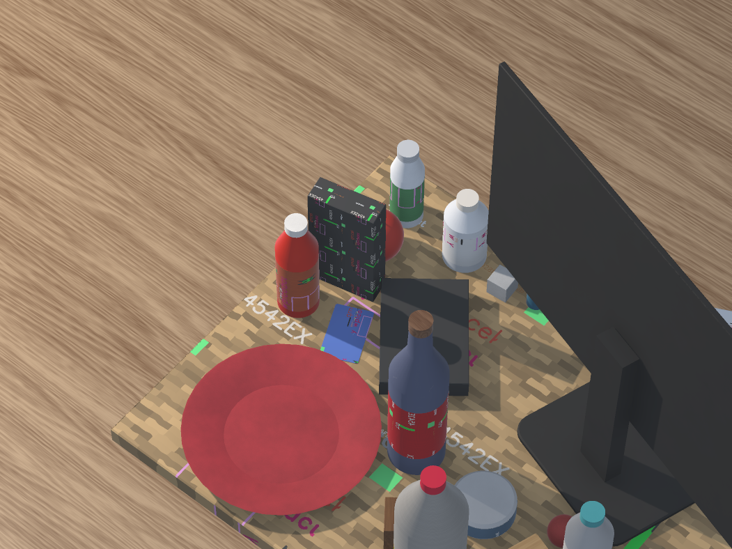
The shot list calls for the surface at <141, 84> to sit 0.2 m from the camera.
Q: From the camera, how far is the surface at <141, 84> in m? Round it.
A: 4.6 m
